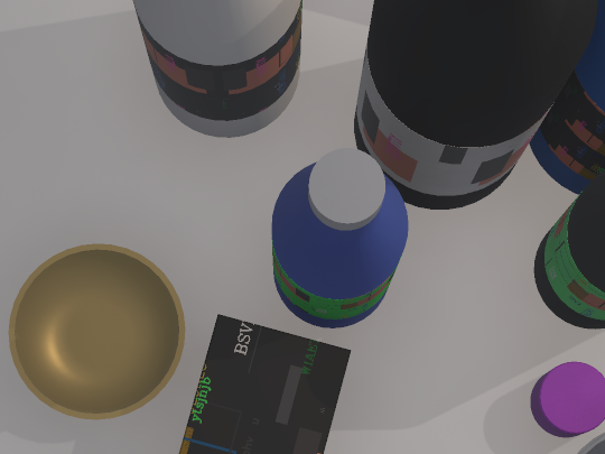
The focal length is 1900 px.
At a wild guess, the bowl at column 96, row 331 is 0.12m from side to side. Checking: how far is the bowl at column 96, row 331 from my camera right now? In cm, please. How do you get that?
True size: about 8.7 cm
Endpoints: (34, 394), (159, 269)
Apparent size = sqrt((159 - 34)^2 + (394 - 269)^2) = 177 px
Depth = focal length * true size / apparent size = 1900 * 8.7 / 177 = 93.4 cm
